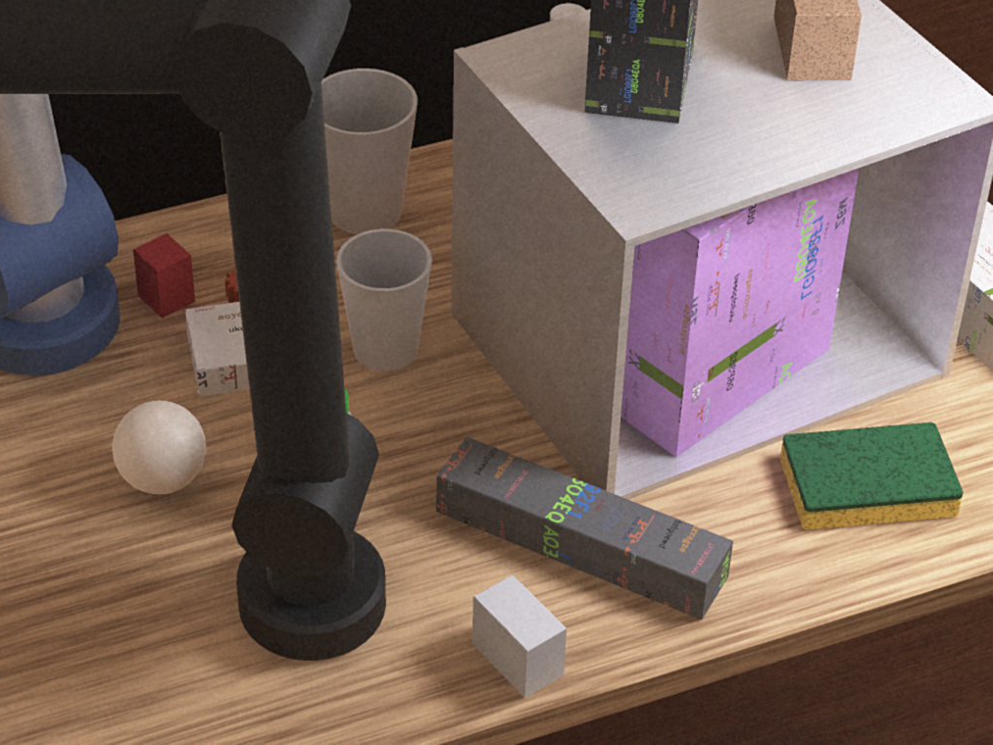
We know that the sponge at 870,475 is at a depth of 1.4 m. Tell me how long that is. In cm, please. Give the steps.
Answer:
Distance = 140.0 cm (your figure)
Edge pixels: (788, 482), (953, 468)
Size in pixels = √((953 − 788)² + (482 − 468)²) = 166 px
Focal length ≈ 2270 px
True size = distance × size in pixels / focal length = 140.0 × 166 / 2270 = 10.2 cm
